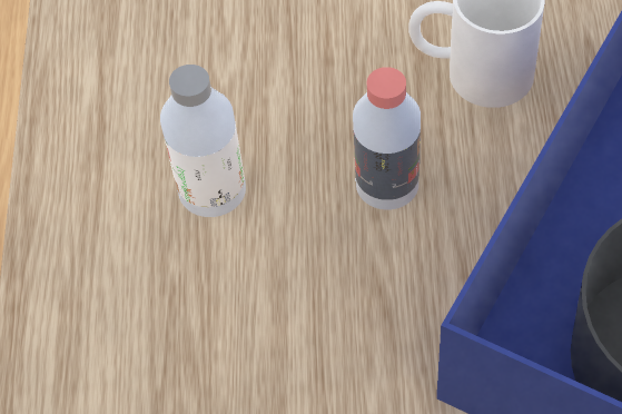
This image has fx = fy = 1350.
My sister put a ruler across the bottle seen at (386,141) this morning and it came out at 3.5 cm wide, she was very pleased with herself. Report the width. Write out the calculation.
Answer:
Physical size = 3.5 cm (your figure)
Answer: 3.5 cm
